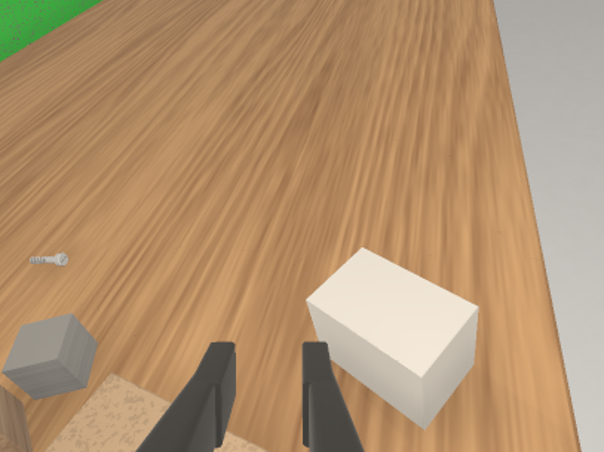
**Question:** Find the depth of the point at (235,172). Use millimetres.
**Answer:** 380 millimetres

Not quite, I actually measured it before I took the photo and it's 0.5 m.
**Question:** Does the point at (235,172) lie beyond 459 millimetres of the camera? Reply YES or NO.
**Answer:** YES

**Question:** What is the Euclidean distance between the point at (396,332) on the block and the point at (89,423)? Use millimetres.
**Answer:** 184 millimetres

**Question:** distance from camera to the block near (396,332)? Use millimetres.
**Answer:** 240 millimetres

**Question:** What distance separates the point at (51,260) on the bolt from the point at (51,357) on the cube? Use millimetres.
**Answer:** 161 millimetres

